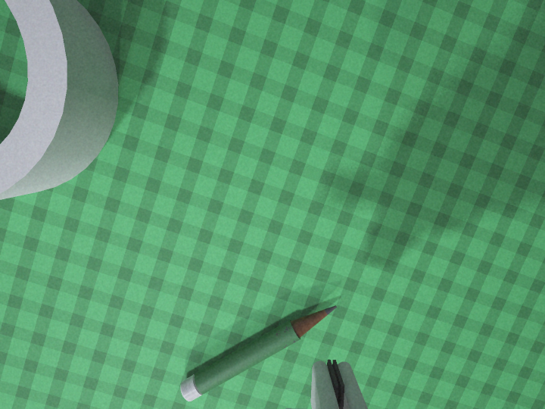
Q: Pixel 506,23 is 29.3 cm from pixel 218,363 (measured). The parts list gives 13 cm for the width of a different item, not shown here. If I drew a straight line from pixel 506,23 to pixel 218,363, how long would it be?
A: 29.3 cm.
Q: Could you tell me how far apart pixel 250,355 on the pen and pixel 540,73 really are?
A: 26.7 cm.
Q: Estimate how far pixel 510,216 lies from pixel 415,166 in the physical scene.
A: 7.7 cm.
